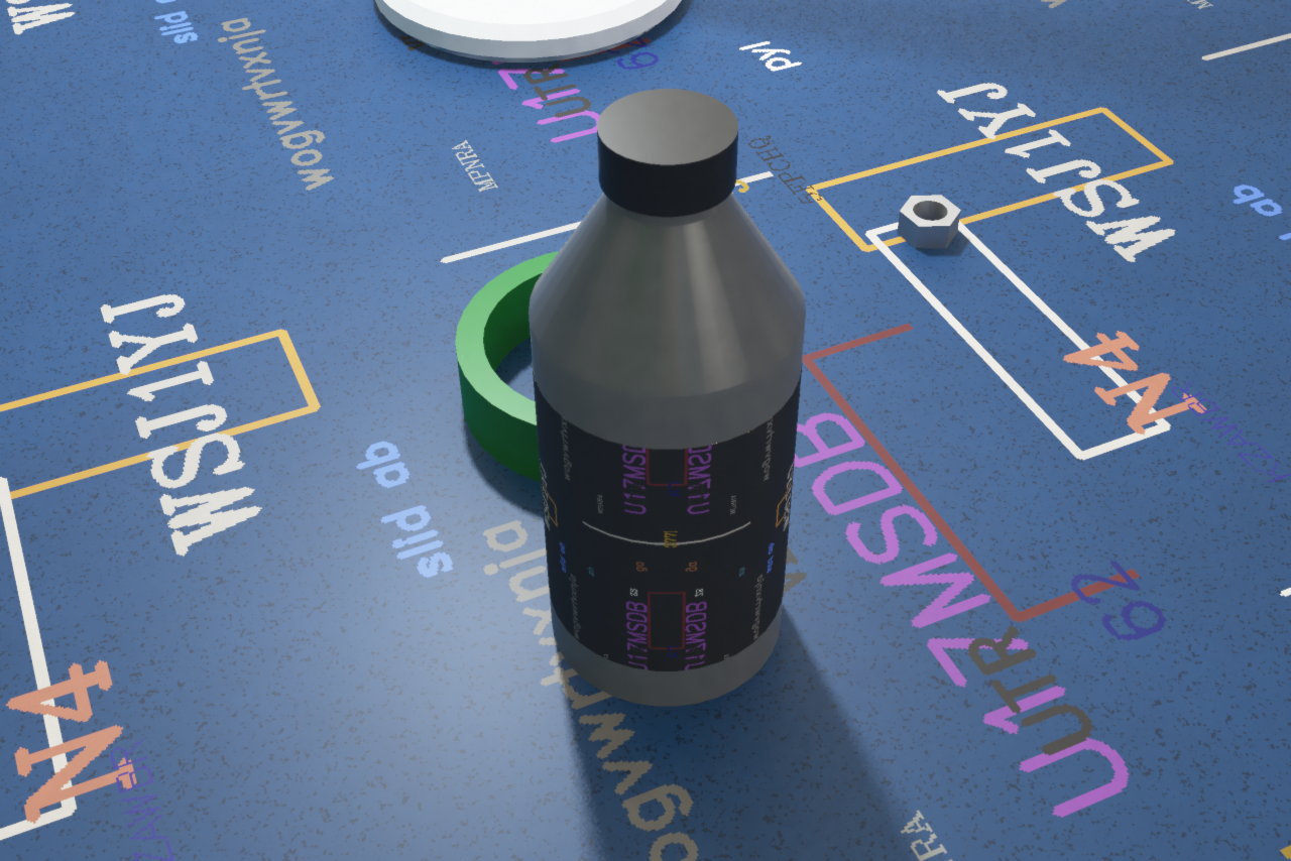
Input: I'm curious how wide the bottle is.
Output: About 6.2 centimeters.
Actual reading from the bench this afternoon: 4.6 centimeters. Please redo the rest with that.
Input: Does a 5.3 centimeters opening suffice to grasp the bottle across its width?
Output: yes
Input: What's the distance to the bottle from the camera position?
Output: It's 25.4 centimeters away.
